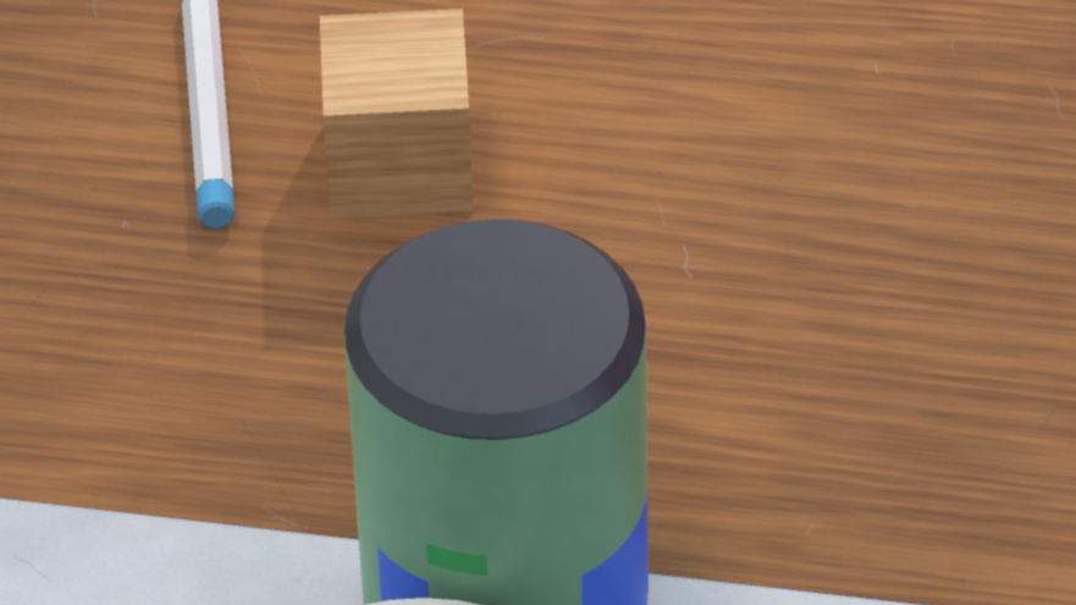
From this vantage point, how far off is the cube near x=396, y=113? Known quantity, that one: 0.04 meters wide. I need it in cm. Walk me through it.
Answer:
Actual size = 4.0 cm (given)
Endpoints: (324, 117), (468, 109)
Size in pixels = √((468 - 324)² + (117 - 109)²) = 144 px
Focal length ≈ 5310 px
Distance = focal length · actual size / size in pixels = 5310 · 4.0 / 144 = 147.5 cm
